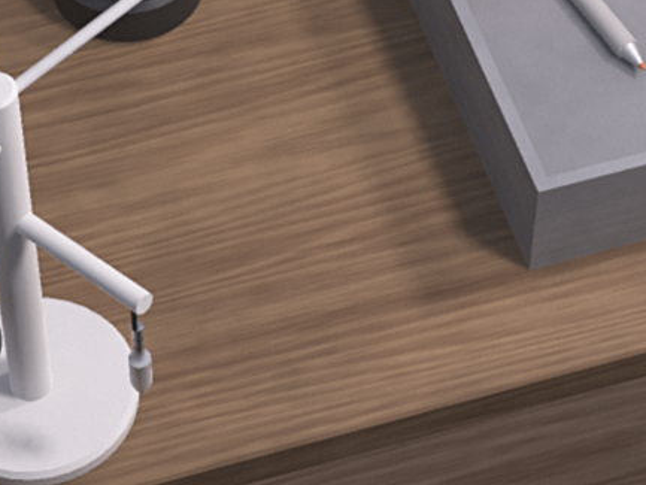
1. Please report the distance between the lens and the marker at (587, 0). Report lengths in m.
approx. 1.74 meters
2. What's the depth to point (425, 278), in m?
approx. 1.64 meters
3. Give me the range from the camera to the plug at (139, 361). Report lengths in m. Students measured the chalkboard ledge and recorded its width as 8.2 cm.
approx. 1.46 meters
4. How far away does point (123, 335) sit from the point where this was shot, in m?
approx. 1.62 meters
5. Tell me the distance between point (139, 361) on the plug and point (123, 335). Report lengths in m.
approx. 0.16 meters
